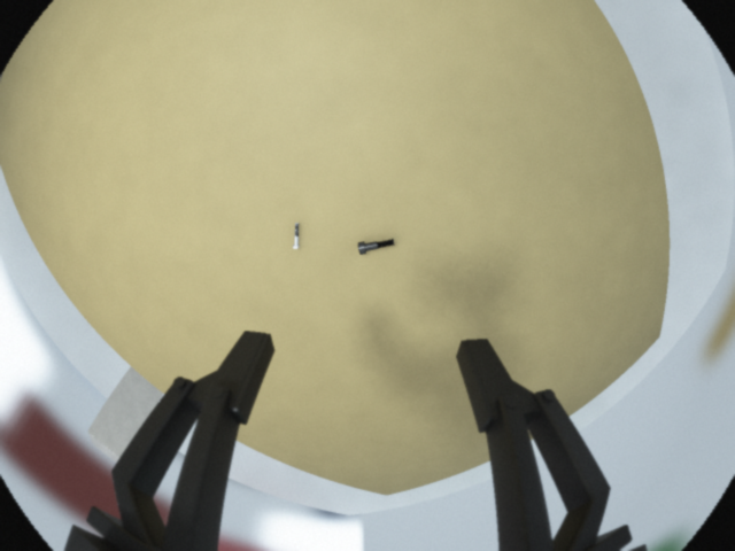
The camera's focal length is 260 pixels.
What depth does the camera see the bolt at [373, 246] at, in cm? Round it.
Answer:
24 cm
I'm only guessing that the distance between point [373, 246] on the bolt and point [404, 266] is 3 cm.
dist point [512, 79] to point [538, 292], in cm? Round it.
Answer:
25 cm
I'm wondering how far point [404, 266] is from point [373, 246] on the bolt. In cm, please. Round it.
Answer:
4 cm
